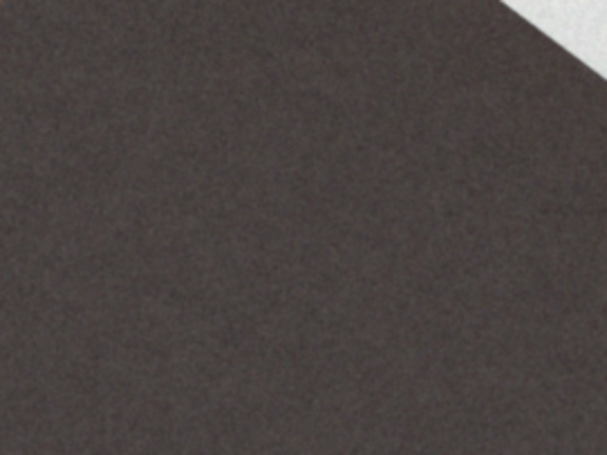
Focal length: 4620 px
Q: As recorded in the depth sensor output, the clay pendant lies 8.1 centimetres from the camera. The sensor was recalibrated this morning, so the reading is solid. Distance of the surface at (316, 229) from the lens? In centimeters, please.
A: Roughly 21.4 centimeters
